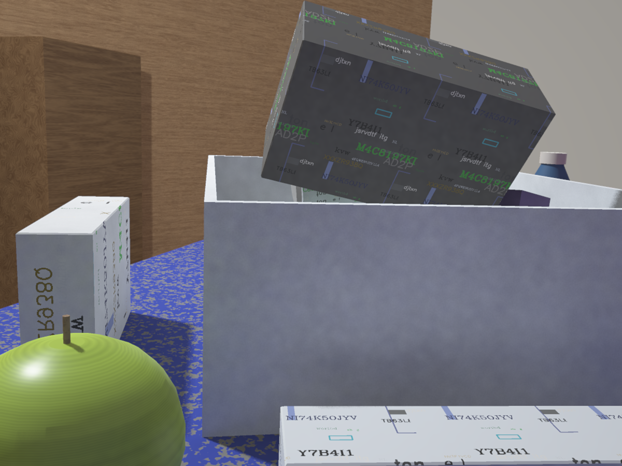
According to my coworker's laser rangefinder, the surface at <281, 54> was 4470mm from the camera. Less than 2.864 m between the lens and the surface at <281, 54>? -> no
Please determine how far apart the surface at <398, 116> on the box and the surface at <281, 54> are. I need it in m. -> 4.264 m
